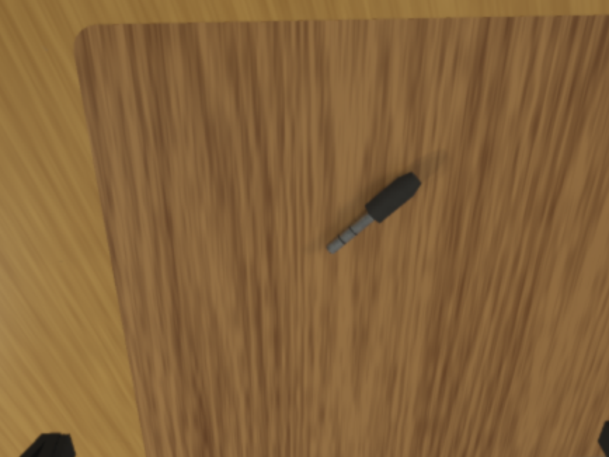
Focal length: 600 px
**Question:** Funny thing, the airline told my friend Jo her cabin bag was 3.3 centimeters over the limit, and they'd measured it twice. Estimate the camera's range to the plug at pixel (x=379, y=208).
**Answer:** Around 29.8 centimeters.

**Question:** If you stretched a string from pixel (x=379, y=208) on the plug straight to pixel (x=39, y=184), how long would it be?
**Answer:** Around 16.6 centimeters.

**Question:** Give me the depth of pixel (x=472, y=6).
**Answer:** Around 26.4 centimeters.

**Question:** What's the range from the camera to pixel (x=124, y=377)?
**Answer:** Around 35.5 centimeters.

